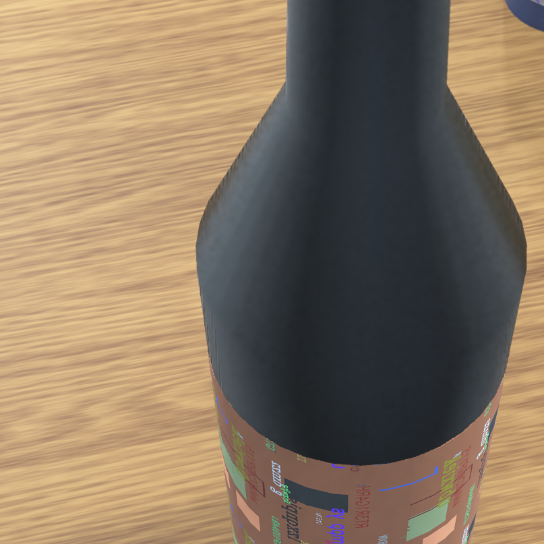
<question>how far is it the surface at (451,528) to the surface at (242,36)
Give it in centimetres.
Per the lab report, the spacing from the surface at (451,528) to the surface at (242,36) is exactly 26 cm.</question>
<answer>I get 26 cm.</answer>
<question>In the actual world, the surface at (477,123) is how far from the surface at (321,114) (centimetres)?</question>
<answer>28.5 cm</answer>
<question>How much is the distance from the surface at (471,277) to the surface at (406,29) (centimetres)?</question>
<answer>I get 5.8 cm.</answer>
